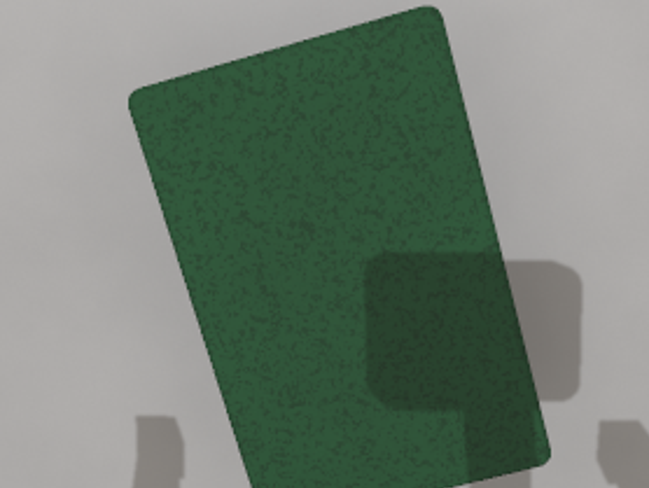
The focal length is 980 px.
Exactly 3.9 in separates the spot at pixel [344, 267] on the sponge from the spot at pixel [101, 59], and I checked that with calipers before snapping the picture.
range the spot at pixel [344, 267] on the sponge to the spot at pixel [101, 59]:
3.9 in
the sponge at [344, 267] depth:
10.4 in
